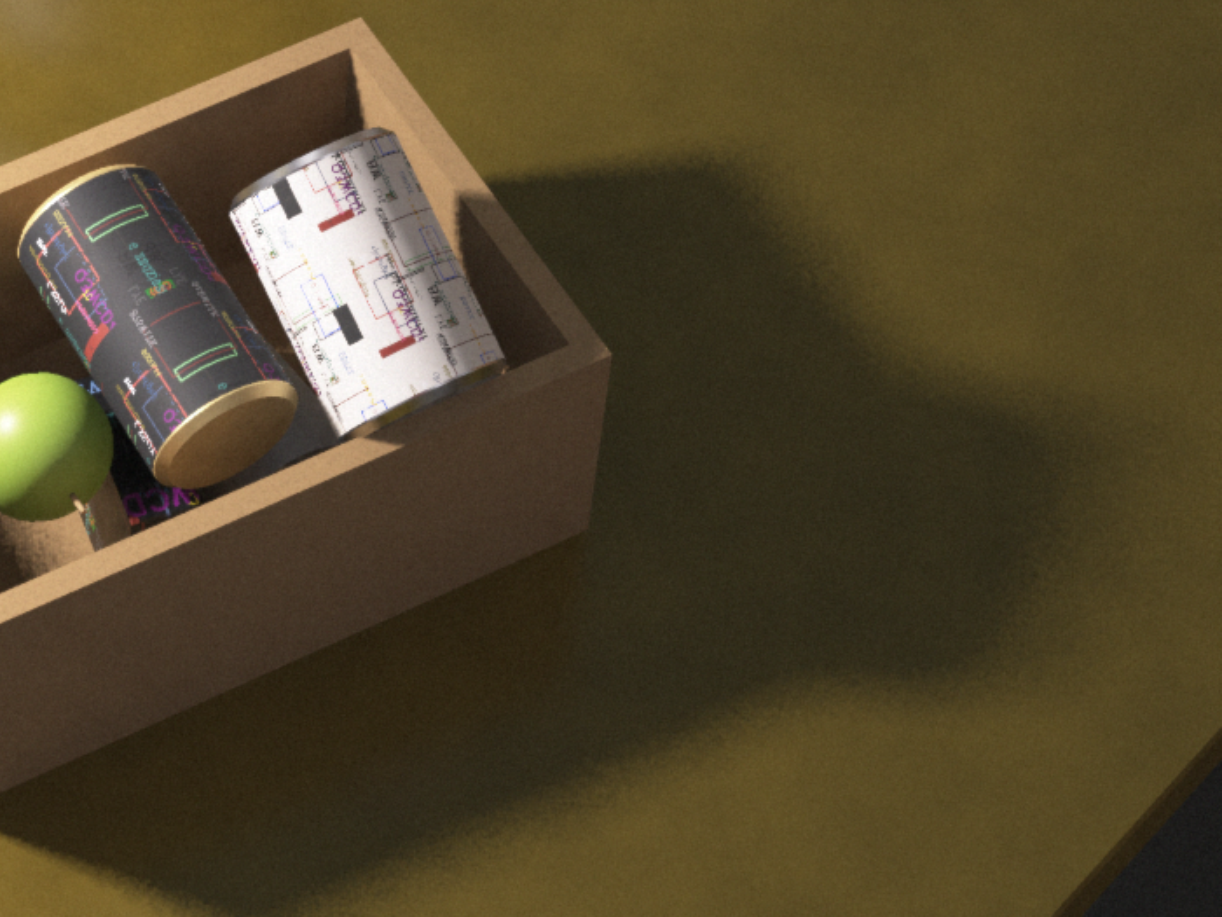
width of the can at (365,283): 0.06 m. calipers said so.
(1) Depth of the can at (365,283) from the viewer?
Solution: 2.18 m.
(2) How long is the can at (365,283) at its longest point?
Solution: 0.09 m.
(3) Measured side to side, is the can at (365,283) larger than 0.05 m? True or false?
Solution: True.
